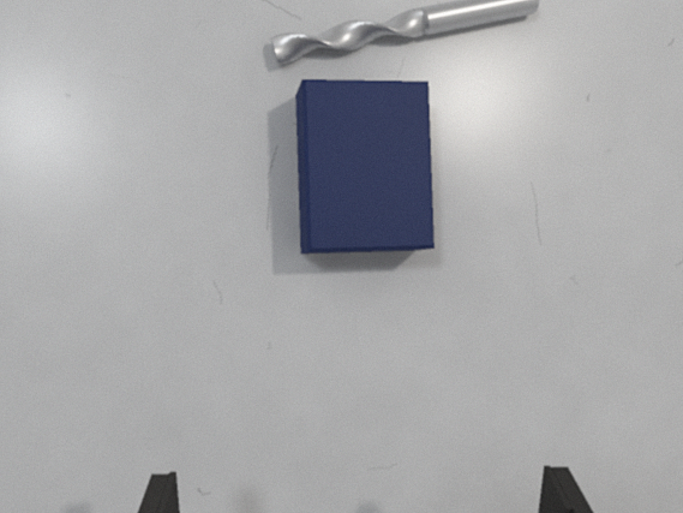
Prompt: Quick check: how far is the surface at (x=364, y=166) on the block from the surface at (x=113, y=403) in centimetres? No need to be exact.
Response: Approximately 11 centimetres.

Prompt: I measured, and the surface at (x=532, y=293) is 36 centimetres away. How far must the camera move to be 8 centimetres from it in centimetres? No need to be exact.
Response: 28 centimetres.

